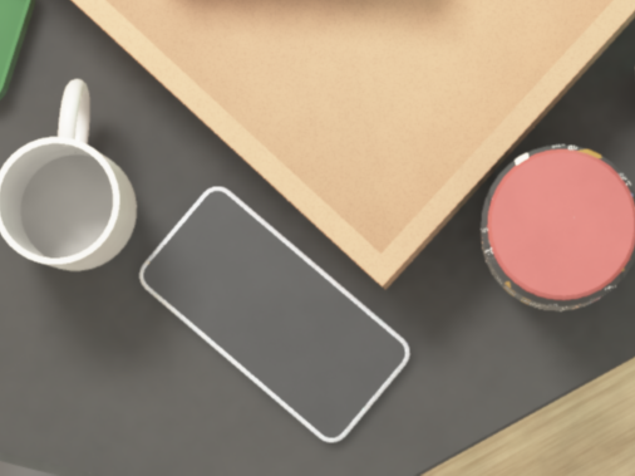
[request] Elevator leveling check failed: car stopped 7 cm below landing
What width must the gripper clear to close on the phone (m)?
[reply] 0.07 meters
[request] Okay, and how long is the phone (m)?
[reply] 0.15 meters
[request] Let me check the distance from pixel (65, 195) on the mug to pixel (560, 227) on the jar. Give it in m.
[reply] 0.31 meters
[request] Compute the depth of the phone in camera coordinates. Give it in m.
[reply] 2.14 meters
